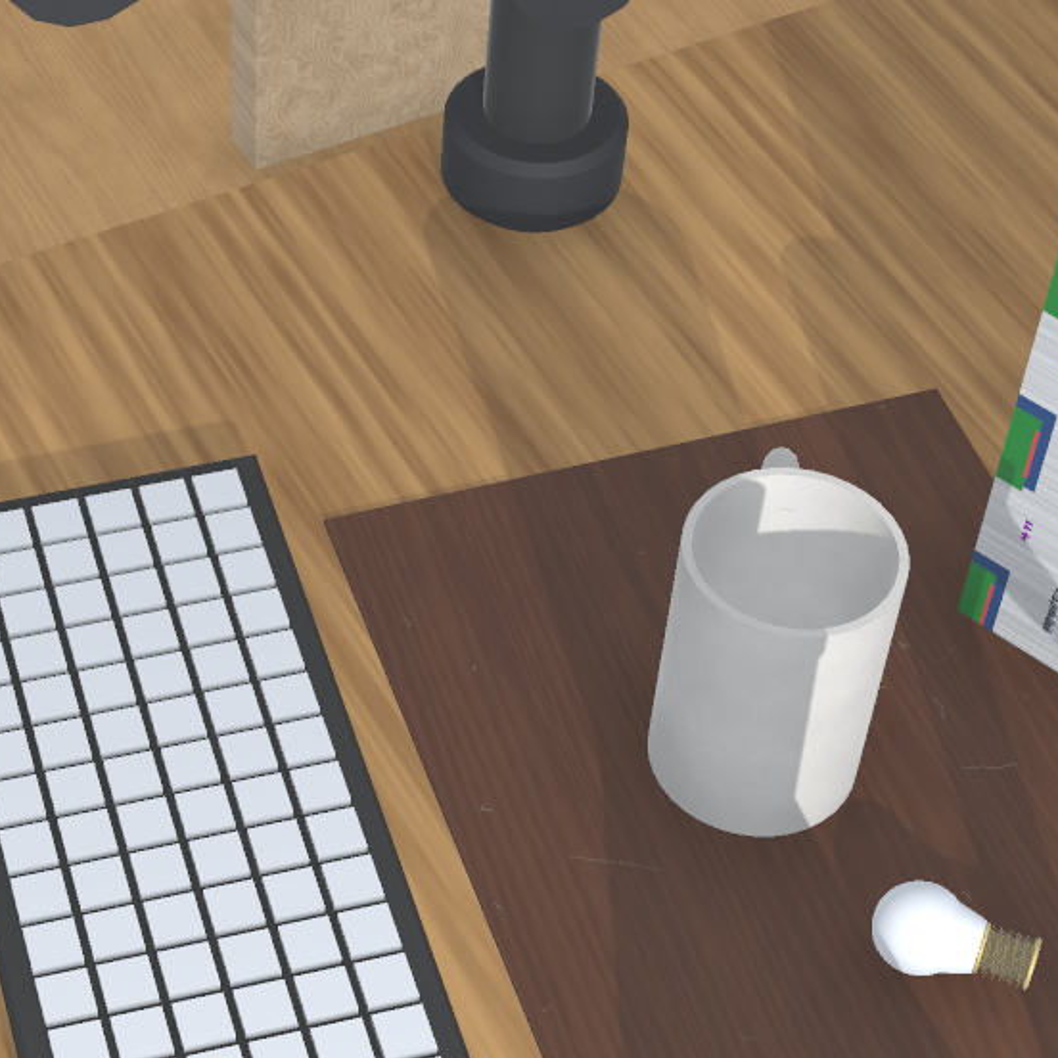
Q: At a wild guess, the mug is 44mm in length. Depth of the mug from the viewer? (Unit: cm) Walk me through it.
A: Real span ≈ 11.9 cm
Endpoints: (723, 828), (816, 472)
Span in pixels = √((816 - 723)² + (828 - 472)²) = 368 px
Focal length ≈ 2890 px
Distance = focal length · real span / span in pixels = 2890 · 11.9 / 368 = 93.5 cm
